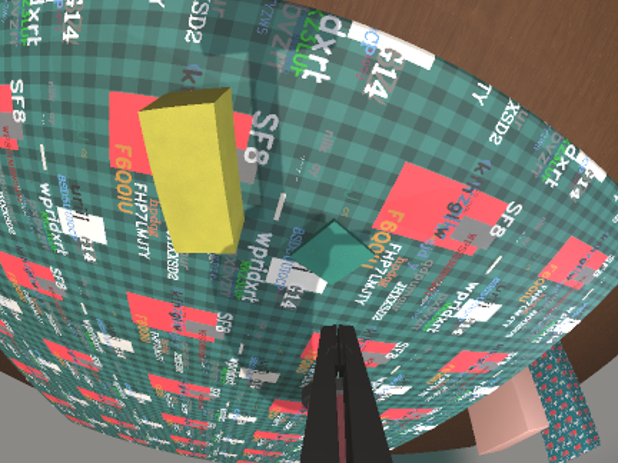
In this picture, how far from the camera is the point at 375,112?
17.5 cm.

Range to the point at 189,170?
15.8 cm.

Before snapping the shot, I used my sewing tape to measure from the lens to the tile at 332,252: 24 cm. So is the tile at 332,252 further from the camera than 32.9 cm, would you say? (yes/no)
No.

